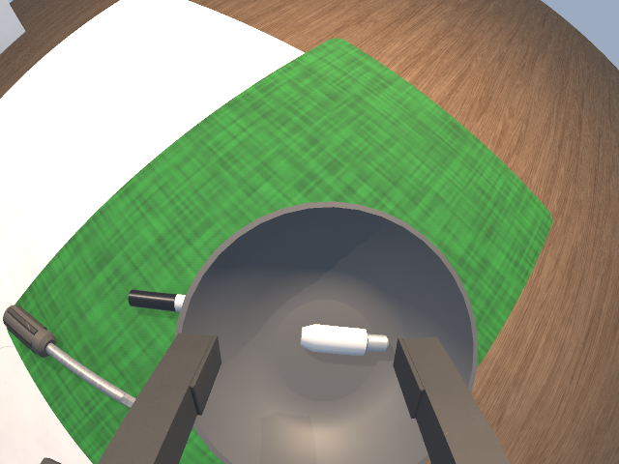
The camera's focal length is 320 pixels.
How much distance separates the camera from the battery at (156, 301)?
16.5 cm
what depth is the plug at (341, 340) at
15.9 cm
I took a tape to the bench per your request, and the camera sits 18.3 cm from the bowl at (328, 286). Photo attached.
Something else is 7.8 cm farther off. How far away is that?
26.1 cm
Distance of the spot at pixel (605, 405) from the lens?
97.5 cm
